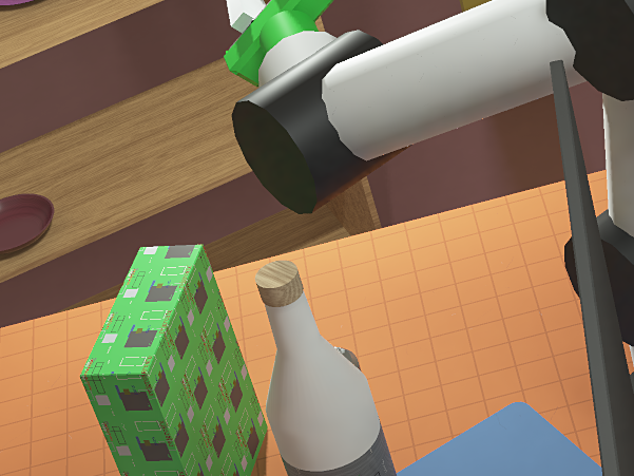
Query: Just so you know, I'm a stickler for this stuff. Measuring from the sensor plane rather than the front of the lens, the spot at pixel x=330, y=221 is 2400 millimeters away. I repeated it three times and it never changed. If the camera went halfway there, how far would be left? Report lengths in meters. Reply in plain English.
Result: Going by the figure you gave, it's 1.2 m.
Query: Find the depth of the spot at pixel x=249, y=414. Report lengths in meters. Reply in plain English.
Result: That's 1.3 m.
